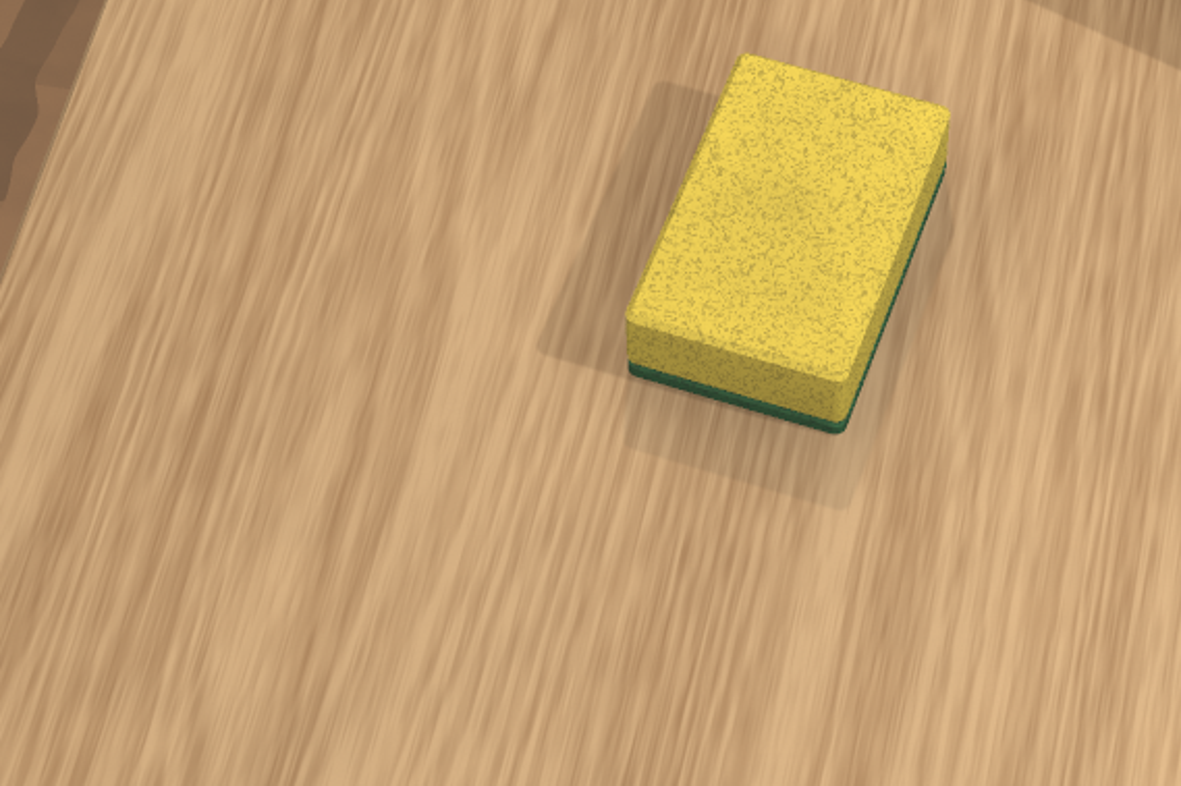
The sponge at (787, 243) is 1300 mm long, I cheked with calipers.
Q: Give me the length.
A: It looks closer to 105 mm, so I'd double-check that 1300 mm.
